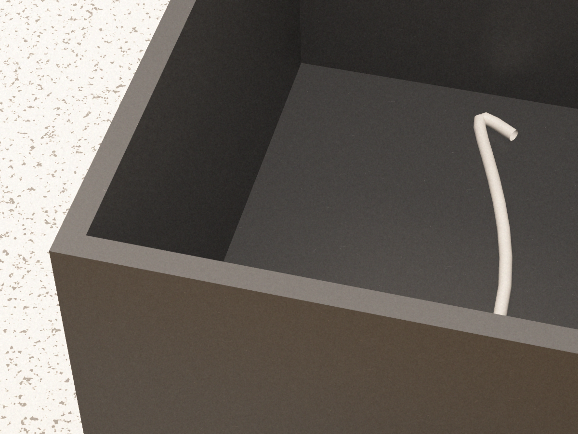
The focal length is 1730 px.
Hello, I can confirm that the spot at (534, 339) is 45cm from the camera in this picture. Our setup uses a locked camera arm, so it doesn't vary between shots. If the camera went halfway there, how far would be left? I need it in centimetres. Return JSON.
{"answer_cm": 22.5}
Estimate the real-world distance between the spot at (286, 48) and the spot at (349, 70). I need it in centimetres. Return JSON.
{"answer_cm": 3.9}
